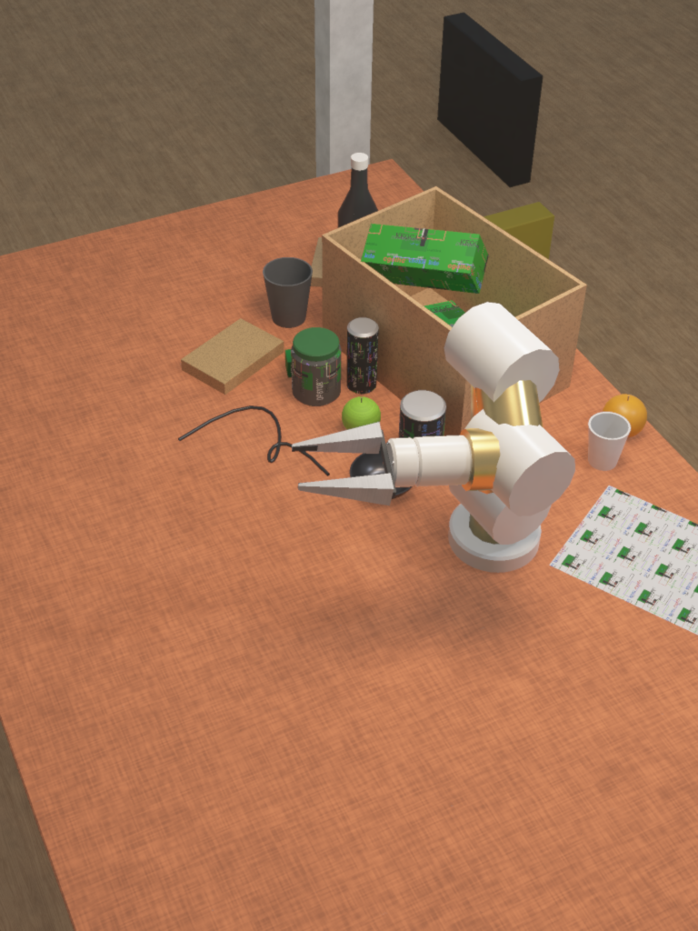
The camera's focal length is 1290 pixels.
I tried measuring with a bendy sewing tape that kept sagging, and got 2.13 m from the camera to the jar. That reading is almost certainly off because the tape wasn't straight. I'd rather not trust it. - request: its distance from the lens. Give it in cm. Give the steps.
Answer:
True size ~ 8.2 cm
Edges: (292, 366), (340, 366)
Apparent size = 340 - 292 = 48 px
Distance from the camera = focal length * true size / apparent size = 1290 * 8.2 / 48 = 220.4 cm
